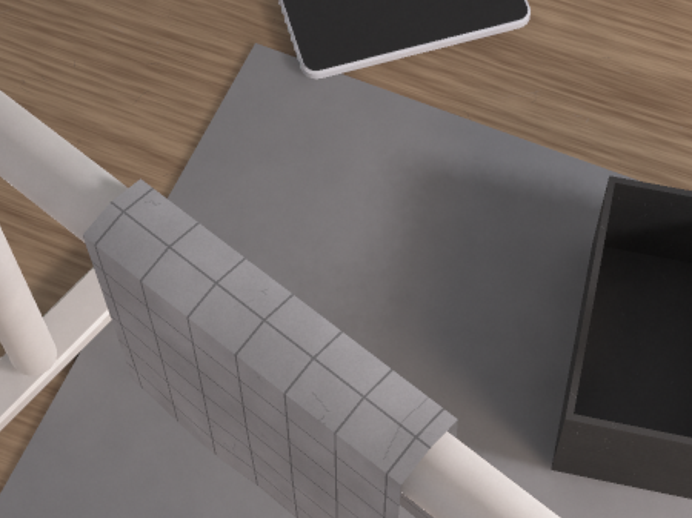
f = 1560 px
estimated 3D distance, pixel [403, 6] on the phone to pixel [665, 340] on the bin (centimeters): 28.6
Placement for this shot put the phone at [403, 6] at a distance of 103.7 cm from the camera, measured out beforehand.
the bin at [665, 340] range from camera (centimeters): 92.6
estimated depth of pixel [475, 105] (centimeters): 101.3
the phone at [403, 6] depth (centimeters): 103.7
